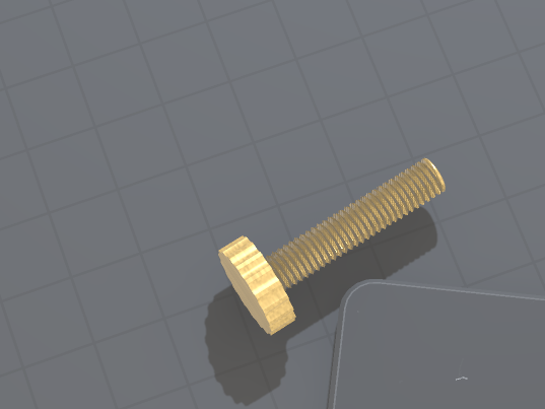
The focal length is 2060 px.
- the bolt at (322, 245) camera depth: 595 millimeters.
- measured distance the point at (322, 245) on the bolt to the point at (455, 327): 45 millimeters.
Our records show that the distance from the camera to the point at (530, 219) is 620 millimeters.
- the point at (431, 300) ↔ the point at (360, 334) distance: 23 millimeters.
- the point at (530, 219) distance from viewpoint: 620 millimeters.
